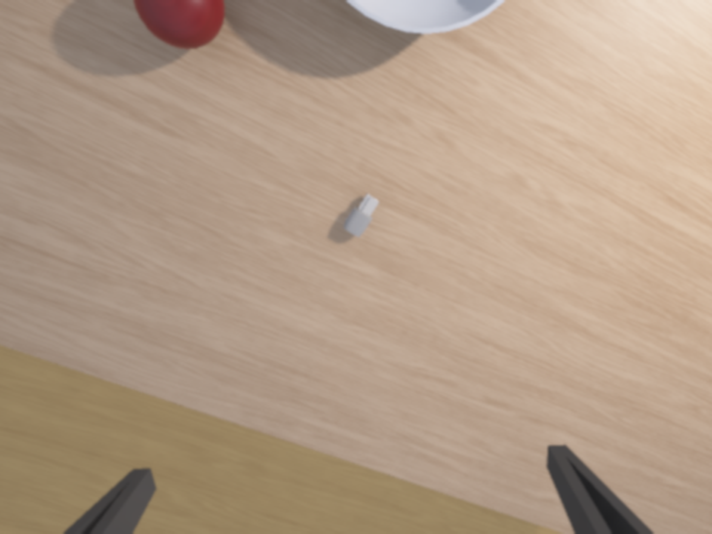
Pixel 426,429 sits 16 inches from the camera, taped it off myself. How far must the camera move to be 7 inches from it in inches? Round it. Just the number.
9
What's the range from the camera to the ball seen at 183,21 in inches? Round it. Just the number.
10
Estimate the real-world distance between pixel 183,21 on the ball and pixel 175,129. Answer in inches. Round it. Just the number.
3
